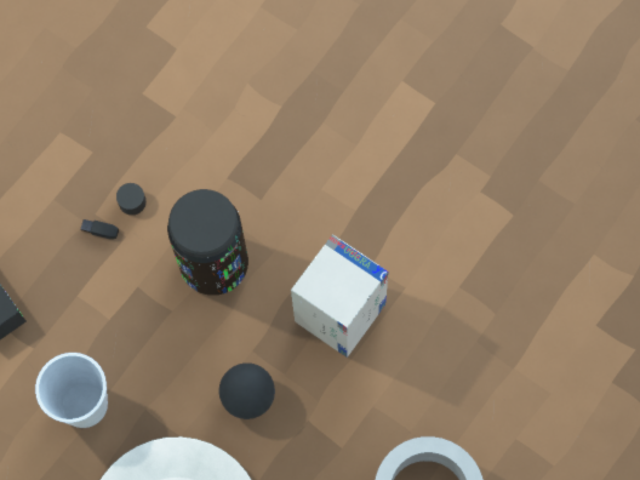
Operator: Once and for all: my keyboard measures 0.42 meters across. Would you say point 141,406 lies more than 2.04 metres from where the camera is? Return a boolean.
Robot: False
